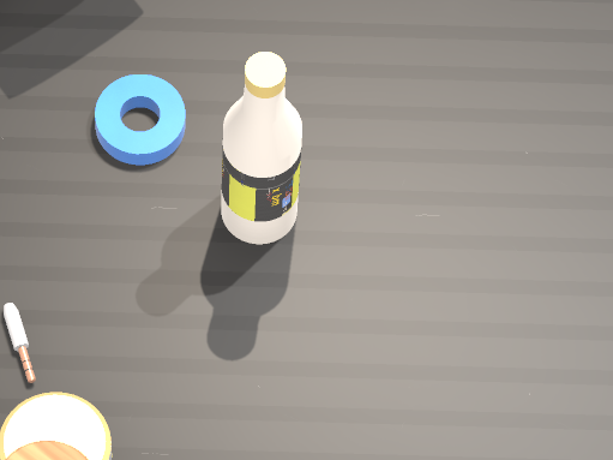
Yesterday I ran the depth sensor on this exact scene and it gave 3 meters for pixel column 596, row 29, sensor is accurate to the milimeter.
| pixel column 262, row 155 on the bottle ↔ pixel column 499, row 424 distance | 0.28 meters |
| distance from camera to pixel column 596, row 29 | 3 meters |
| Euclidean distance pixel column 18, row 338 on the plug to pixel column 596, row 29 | 0.54 meters |
